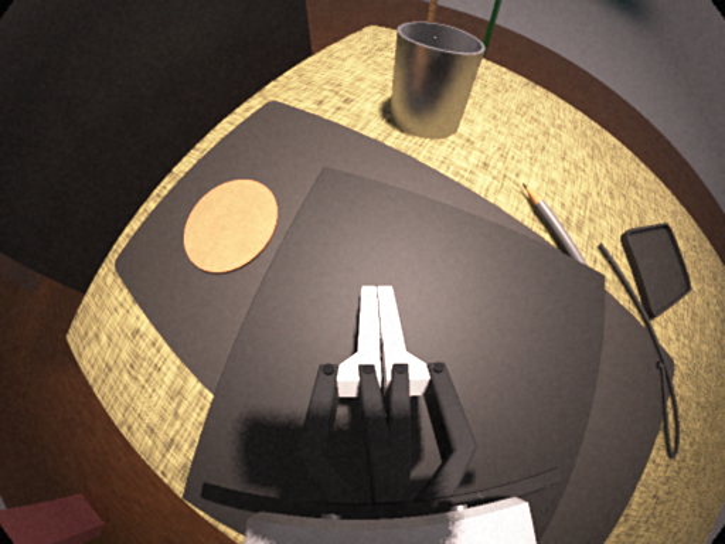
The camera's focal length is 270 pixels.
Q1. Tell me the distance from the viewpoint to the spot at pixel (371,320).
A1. approximately 4.9 inches

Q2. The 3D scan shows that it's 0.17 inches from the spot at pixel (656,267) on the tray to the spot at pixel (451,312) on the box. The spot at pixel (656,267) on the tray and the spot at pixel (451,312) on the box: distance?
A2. I think there's been a mix-up: it looks like 13.2 inches, not 0.17 inches.

